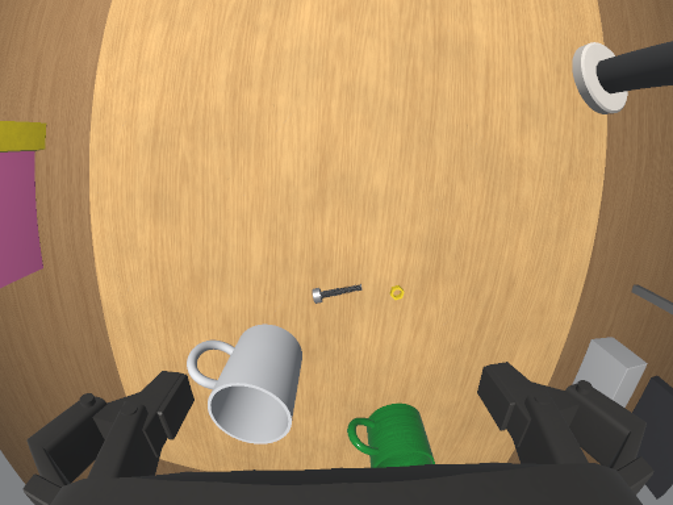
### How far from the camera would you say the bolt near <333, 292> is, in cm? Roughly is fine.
approx. 31 centimetres

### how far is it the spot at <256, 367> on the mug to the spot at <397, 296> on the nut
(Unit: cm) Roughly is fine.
approx. 15 centimetres

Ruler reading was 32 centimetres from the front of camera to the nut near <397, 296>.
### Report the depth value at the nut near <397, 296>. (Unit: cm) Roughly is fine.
32 centimetres

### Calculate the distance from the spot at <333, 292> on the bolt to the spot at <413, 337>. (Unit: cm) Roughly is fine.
approx. 11 centimetres

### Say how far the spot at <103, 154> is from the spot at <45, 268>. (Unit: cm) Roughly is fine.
approx. 165 centimetres

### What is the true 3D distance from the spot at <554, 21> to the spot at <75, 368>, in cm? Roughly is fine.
approx. 241 centimetres

